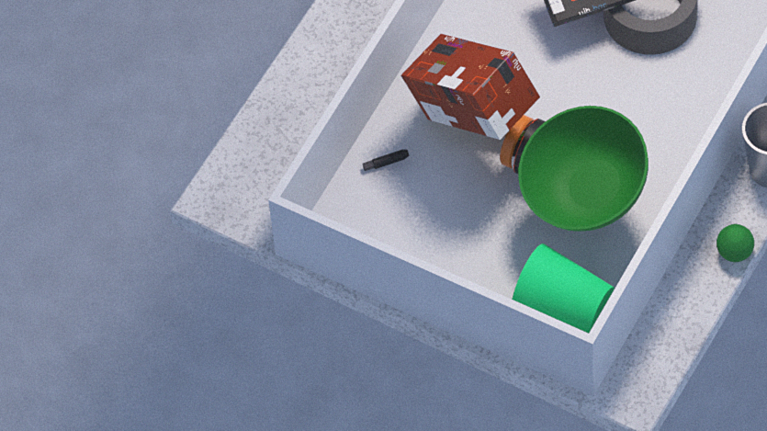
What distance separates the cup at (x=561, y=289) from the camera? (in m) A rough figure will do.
4.7
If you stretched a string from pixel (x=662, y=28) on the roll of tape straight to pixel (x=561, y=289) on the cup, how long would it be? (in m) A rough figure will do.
0.4
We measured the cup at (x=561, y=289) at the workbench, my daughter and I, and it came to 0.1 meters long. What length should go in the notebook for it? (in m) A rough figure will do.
0.1
